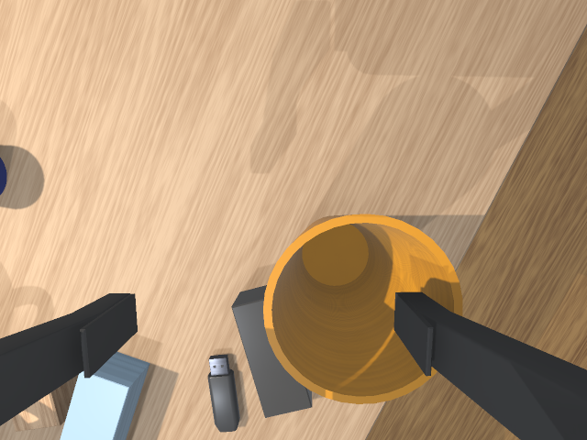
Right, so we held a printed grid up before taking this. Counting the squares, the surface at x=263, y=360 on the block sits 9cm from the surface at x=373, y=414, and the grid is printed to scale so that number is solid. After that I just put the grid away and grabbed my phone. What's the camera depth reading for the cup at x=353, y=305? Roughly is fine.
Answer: roughly 16cm
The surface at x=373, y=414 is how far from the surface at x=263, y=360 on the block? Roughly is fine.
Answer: 9cm
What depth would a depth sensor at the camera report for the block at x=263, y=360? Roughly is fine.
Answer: roughly 18cm
